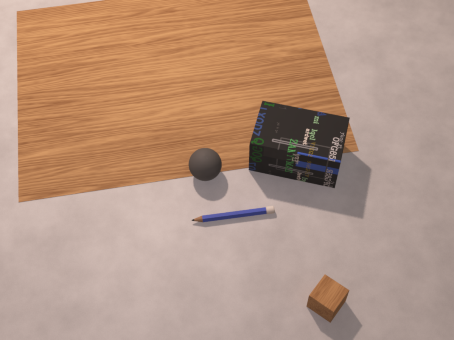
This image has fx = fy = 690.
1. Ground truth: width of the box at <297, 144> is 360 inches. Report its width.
That 360 inches doesn't fit this picture. I'd estimate 4.5 inches.
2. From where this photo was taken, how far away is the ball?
34 inches
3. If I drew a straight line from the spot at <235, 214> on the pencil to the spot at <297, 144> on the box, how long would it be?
4.6 inches
